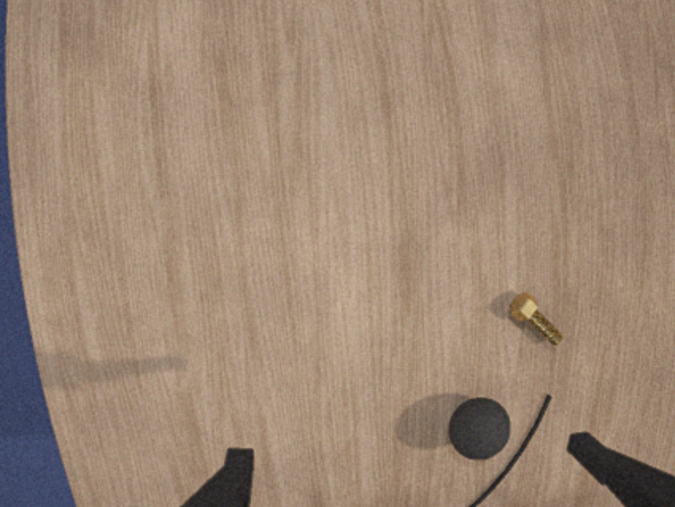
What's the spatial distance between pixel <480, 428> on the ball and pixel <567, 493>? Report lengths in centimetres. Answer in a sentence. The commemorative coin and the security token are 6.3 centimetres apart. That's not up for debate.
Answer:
The Euclidean distance from pixel <480, 428> on the ball to pixel <567, 493> measures 14.4 cm.
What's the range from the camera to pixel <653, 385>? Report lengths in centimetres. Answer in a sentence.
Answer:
Measured from the camera, pixel <653, 385> is 32.1 cm away.
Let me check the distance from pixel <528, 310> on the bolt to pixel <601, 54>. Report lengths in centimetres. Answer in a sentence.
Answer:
In the real scene, pixel <528, 310> on the bolt and pixel <601, 54> are separated by 18.5 cm, point to point.
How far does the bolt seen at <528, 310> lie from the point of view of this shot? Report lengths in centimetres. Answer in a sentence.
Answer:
Measured from the camera, the bolt seen at <528, 310> is 28 cm away.
